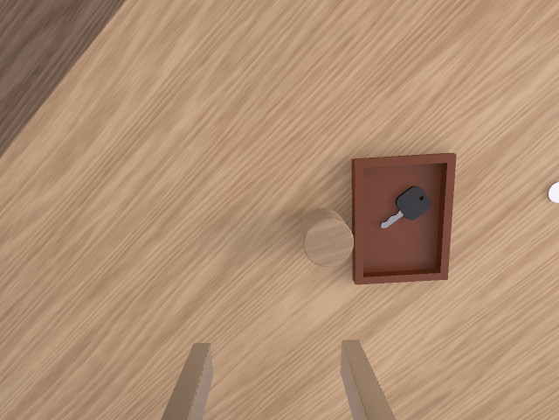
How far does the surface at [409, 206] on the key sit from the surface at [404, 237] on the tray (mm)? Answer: 31 mm.
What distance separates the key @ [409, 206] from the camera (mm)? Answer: 281 mm.
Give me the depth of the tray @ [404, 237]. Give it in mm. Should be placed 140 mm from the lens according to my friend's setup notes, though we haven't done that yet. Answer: 292 mm.
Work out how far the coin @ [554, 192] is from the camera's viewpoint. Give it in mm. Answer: 283 mm.
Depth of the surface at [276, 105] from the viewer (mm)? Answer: 268 mm.
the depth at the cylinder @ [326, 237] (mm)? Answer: 253 mm.
